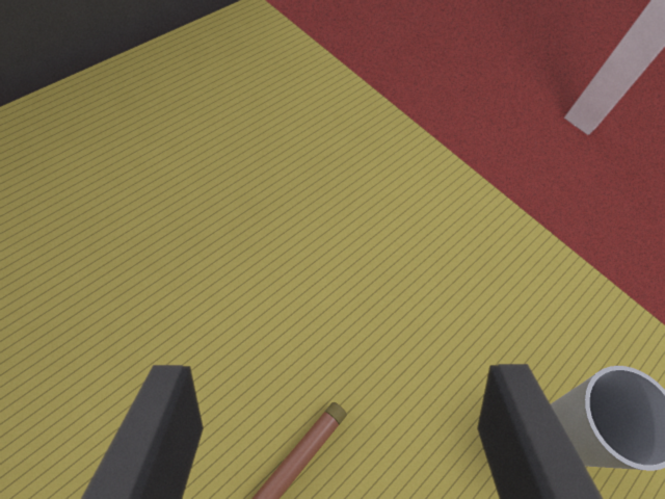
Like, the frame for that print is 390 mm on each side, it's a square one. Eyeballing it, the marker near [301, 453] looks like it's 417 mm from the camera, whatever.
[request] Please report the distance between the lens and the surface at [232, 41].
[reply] 598 mm
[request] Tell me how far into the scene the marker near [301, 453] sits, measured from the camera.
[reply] 362 mm
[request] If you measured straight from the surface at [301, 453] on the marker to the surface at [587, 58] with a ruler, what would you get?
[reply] 2188 mm
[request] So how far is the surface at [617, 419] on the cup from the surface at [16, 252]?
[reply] 534 mm
